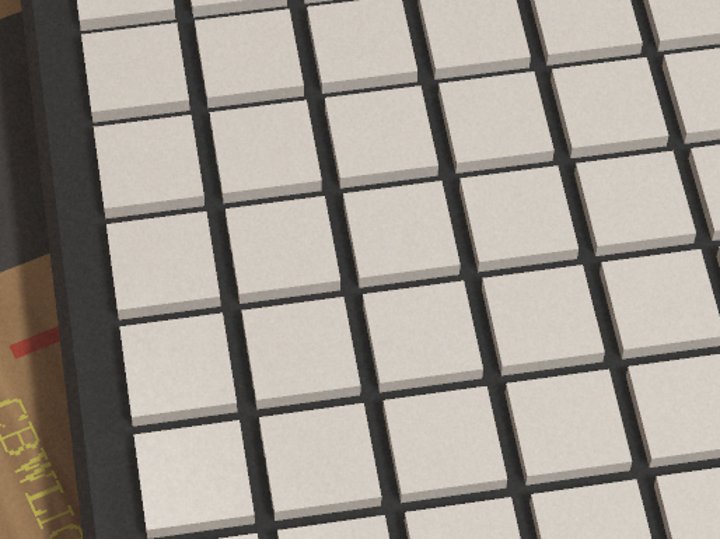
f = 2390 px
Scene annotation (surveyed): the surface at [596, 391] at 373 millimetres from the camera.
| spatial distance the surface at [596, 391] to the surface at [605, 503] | 19 millimetres. |
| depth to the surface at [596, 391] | 373 millimetres. |
